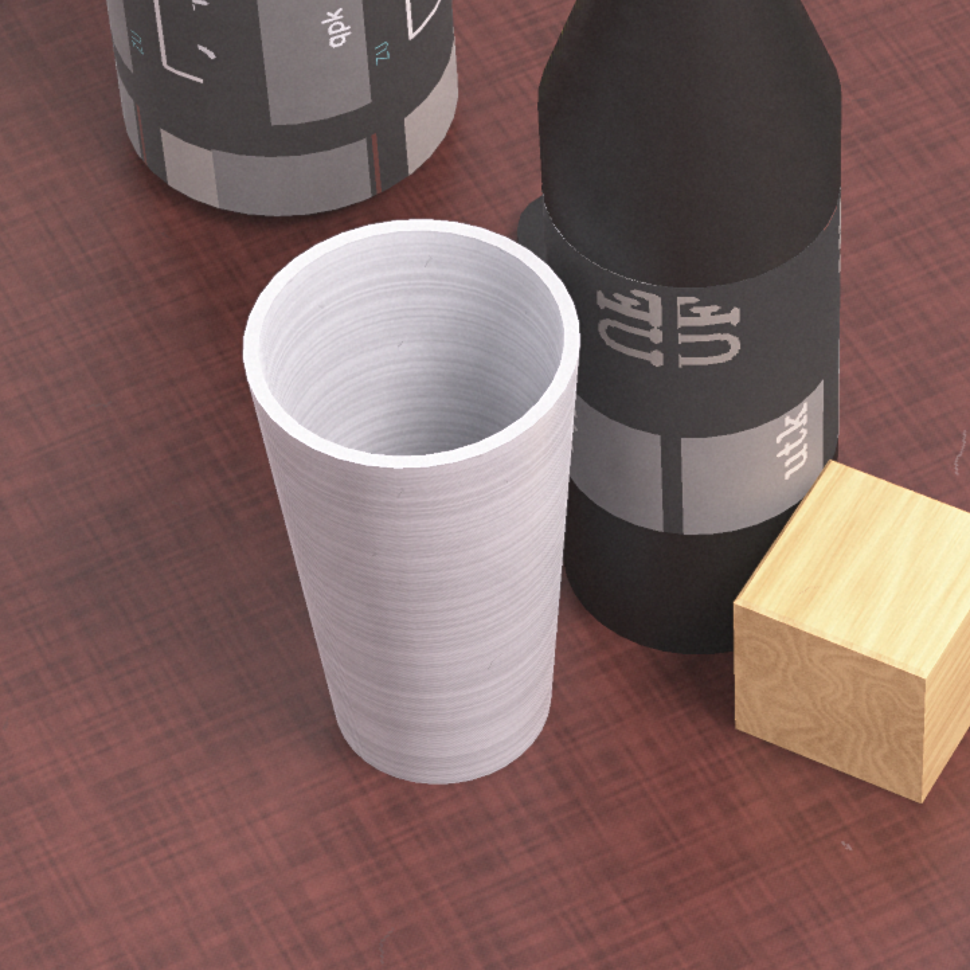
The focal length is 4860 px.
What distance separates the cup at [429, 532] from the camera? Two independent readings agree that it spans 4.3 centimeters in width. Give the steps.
Real size = 4.3 cm (given)
Endpoints: (288, 536), (568, 463)
Size in the image = sqrt((568 - 288)^2 + (536 - 463)^2) = 289 px
Depth = focal length * real size / size in the image = 4860 * 4.3 / 289 = 72.3 cm
